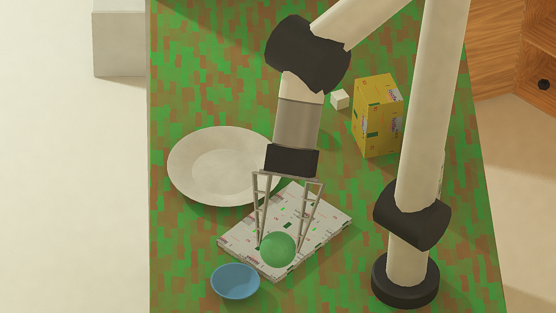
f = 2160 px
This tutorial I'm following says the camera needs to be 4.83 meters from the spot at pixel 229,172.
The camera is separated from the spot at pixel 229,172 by 3.93 meters.
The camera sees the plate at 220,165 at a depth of 3.94 meters.
